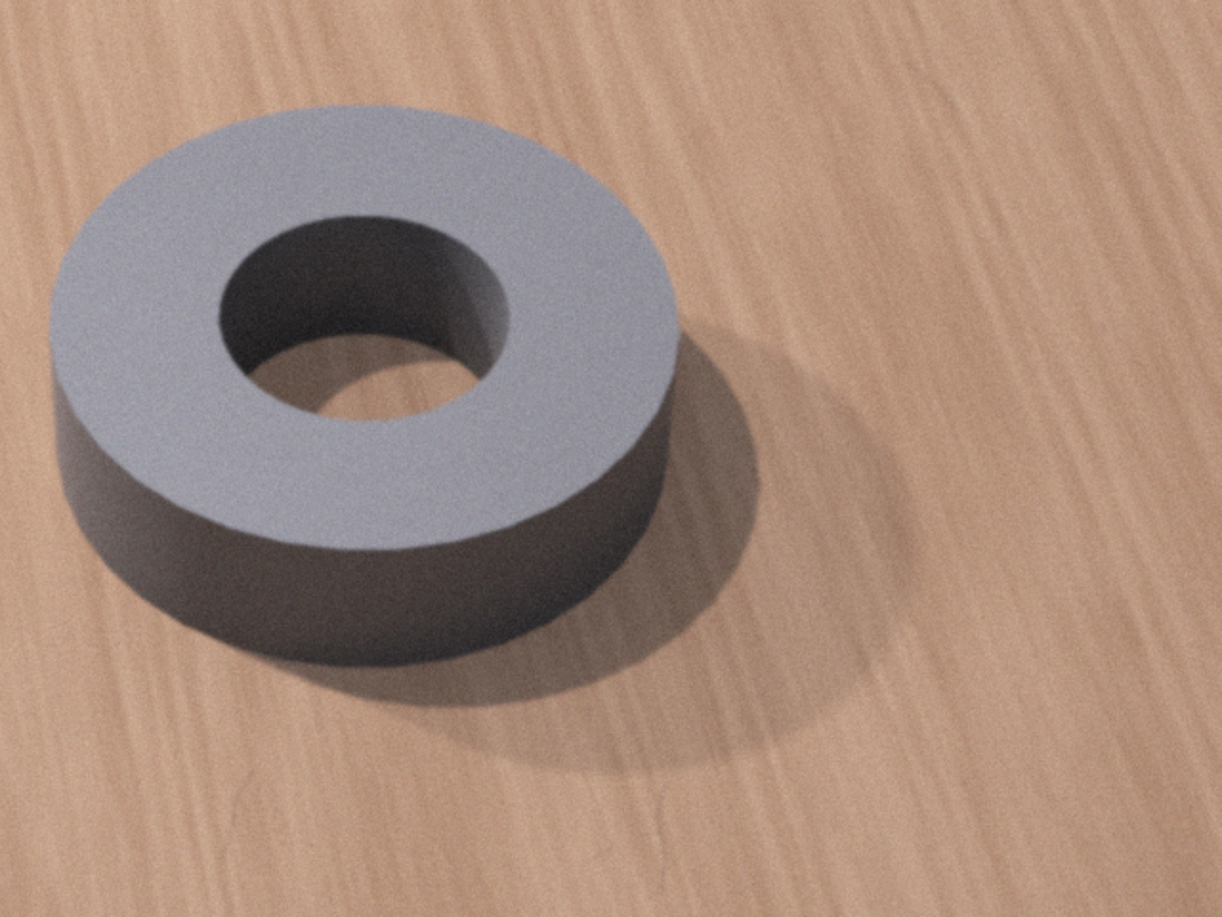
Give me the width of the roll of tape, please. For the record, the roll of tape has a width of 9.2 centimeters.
9.2 centimeters.

